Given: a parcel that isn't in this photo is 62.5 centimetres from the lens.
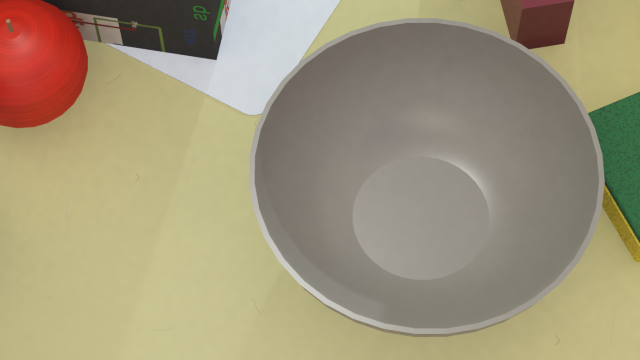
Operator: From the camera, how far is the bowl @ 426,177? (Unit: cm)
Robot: About 96.8 centimeters.
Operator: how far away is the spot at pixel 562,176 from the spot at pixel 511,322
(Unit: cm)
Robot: About 8.6 centimeters.
